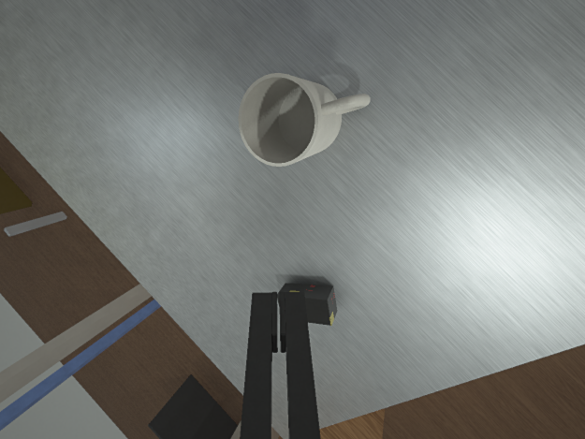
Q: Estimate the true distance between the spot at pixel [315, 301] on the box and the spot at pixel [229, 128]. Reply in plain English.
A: Going straight from the spot at pixel [315, 301] on the box to the spot at pixel [229, 128] covers 25.7 cm.
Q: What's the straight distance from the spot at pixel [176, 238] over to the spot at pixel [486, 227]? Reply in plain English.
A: In the real scene, the spot at pixel [176, 238] and the spot at pixel [486, 227] are separated by 44.2 cm, point to point.
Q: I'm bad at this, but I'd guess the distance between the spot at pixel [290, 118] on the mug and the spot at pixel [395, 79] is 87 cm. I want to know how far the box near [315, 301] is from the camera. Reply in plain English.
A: In camera coordinates, the box near [315, 301] has a depth of 36.4 cm.
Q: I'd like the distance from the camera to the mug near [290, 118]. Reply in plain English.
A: Seen from the camera, the mug near [290, 118] lies at a depth of 32.6 cm.
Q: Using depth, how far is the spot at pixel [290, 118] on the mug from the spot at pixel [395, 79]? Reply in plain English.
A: The direct distance between the spot at pixel [290, 118] on the mug and the spot at pixel [395, 79] works out to 11.6 cm.
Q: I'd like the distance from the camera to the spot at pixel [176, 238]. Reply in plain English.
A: The camera sees the spot at pixel [176, 238] at a depth of 47.2 cm.
